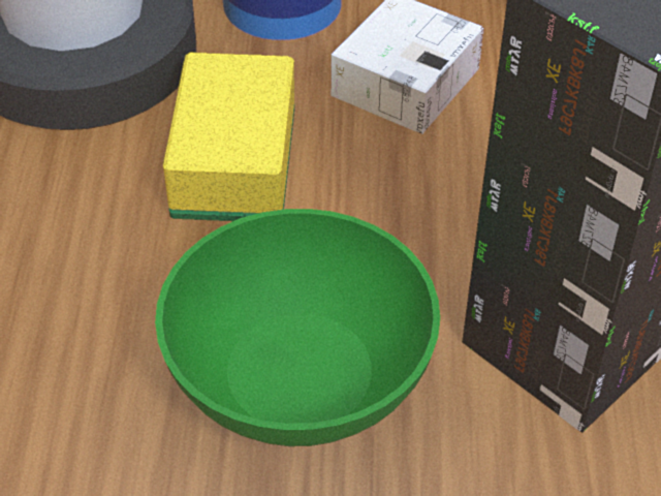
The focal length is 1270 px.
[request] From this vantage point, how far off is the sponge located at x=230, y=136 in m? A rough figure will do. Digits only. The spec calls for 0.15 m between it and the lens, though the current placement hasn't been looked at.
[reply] 0.61
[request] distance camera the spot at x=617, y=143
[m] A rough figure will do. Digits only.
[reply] 0.43
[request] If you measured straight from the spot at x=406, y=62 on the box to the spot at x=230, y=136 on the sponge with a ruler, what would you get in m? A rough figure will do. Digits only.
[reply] 0.11
